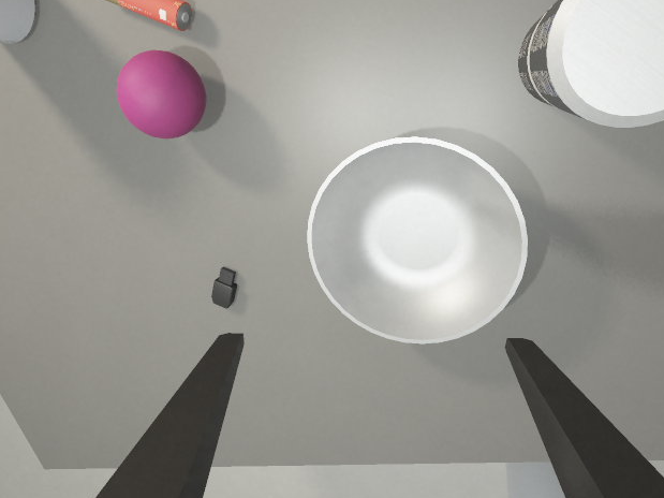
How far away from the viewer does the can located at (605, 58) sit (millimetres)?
140mm, roughly.
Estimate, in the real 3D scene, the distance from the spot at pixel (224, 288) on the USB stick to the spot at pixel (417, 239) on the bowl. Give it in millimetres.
It comes to 164mm.
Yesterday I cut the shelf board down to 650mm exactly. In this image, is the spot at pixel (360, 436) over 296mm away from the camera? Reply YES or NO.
YES
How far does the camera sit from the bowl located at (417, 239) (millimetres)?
Around 314mm.
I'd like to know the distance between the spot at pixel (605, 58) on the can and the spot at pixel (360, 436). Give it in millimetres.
Approximately 345mm.
